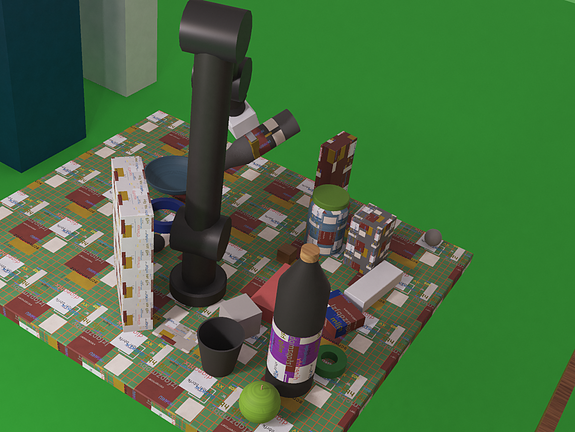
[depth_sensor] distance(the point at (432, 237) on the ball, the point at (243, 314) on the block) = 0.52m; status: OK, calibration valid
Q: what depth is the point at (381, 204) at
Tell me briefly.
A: The depth is 3.33m.
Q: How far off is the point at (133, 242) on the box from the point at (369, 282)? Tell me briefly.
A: I get 0.52m.
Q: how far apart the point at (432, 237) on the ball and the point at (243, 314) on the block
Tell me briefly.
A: According to the information above, 0.52m.
